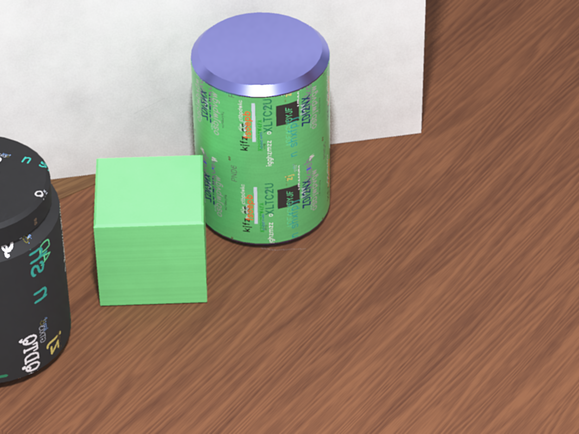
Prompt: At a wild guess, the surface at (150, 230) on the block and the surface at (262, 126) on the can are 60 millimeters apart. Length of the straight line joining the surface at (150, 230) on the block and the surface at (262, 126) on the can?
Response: About 81 millimeters

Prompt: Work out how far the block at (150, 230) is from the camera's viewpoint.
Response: About 1209 millimeters

